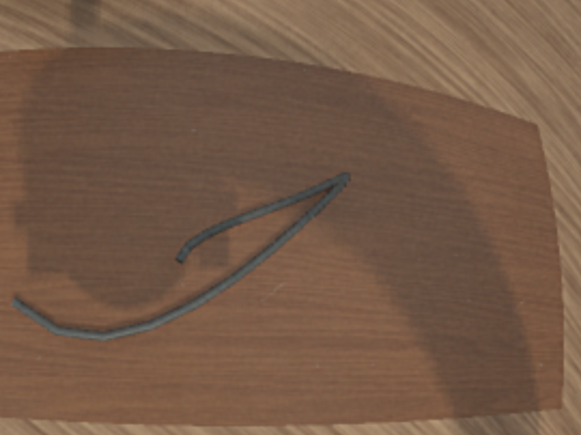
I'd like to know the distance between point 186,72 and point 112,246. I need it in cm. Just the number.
10.7
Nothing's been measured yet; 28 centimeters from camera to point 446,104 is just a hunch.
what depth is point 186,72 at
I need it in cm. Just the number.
25.1
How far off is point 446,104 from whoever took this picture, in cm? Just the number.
30.5
